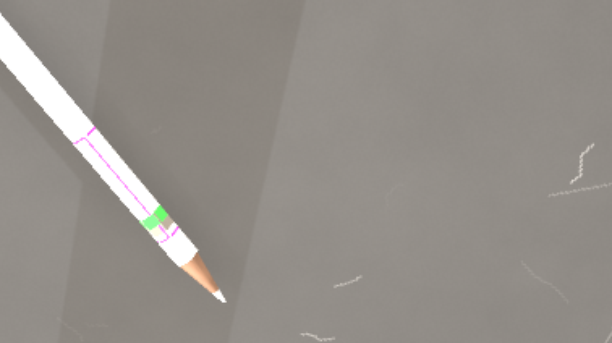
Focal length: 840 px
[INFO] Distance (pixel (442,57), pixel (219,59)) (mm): 58
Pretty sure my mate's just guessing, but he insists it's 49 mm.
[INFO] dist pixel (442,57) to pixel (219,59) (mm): 58
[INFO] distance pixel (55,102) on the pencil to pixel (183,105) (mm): 33
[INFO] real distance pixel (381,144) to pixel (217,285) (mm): 63
